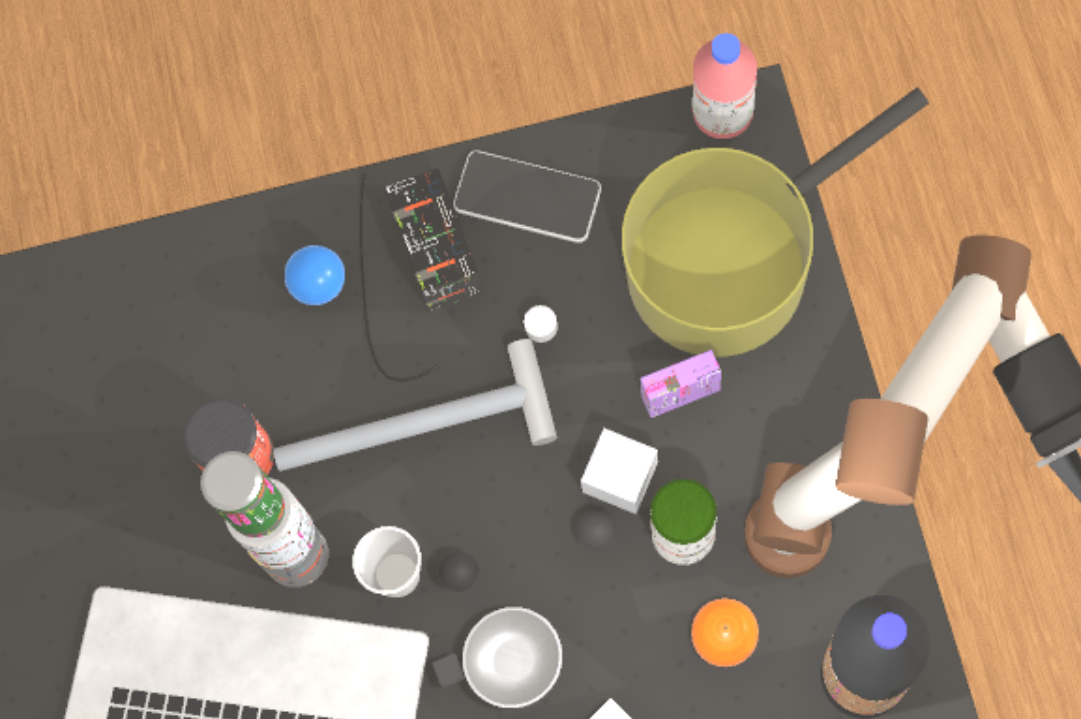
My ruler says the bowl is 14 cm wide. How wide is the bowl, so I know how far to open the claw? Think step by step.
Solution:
Actual size ≈ 14.0 cm (from the question)
So the width is 14.0 cm.
